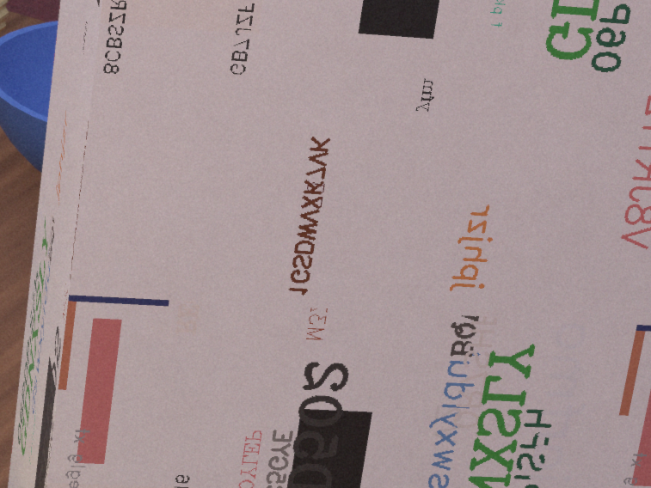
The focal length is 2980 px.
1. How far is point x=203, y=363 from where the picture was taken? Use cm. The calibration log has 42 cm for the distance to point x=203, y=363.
The depth is 42 cm.
